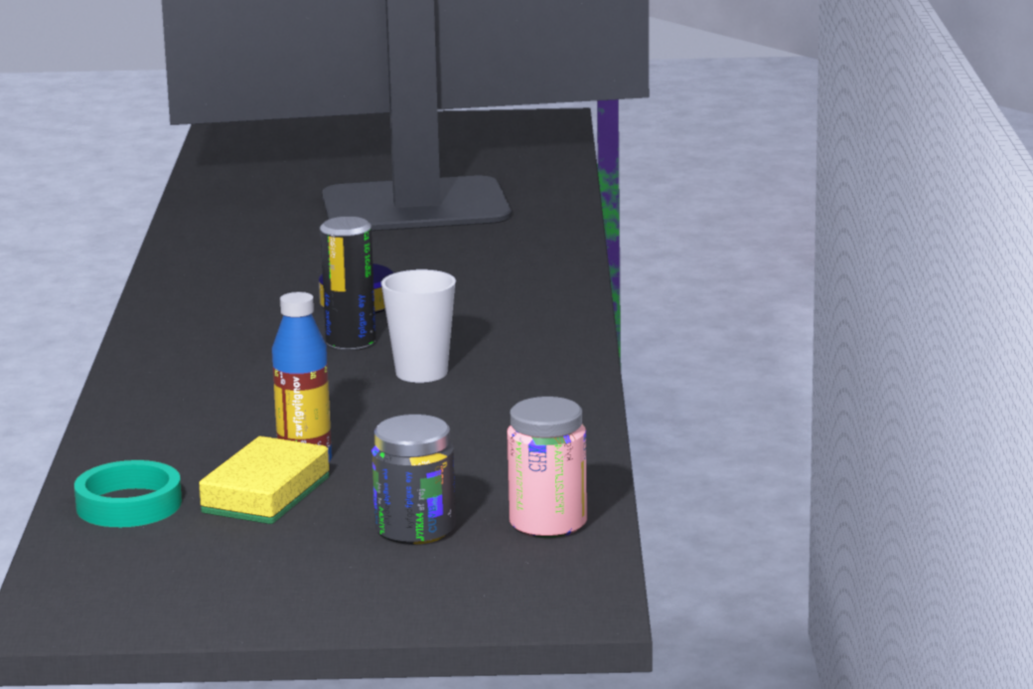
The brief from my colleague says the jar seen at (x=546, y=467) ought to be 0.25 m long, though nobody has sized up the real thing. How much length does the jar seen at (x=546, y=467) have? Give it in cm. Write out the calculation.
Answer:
Depth ≈ 229.7 cm
Opposite edges: (546, 397), (548, 537)
Span in pixels = sqrt((548 - 546)^2 + (537 - 397)^2) = 140 px
Focal length ≈ 2620 px
Actual span = depth * span in pixels / focal length = 229.7 * 140 / 2620 = 12.3 cm
